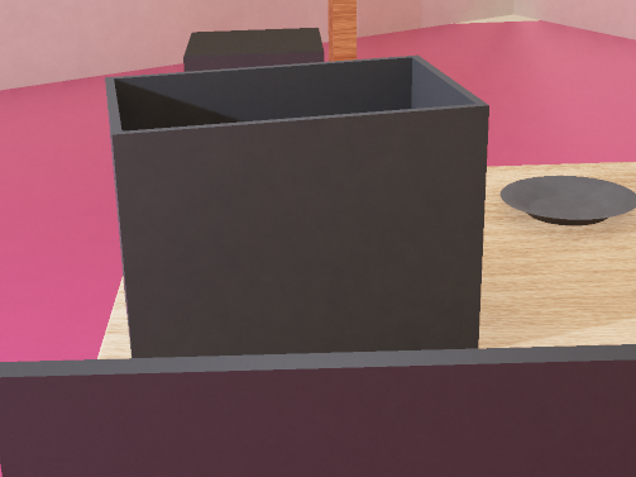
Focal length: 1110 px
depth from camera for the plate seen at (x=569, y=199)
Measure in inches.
52.6 inches from the camera.
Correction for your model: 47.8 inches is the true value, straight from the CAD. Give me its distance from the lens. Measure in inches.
The camera is 47.8 inches from the plate seen at (x=569, y=199).
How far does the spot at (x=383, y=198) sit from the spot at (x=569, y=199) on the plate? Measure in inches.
I get 17.6 inches.
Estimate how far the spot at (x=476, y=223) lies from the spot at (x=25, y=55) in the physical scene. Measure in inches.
It comes to 141 inches.
